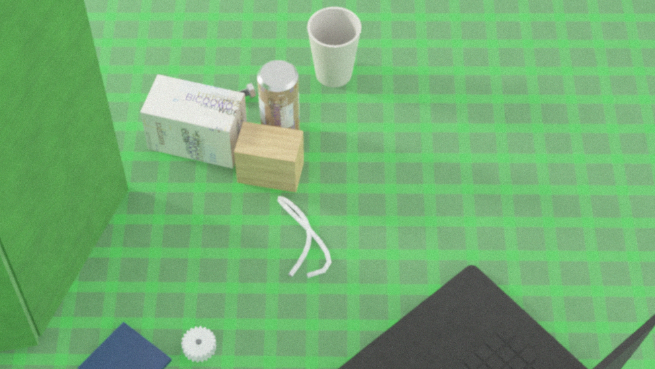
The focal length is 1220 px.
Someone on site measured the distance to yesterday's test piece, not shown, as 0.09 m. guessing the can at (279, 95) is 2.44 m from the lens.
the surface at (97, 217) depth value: 1.55 m
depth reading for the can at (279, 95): 1.56 m
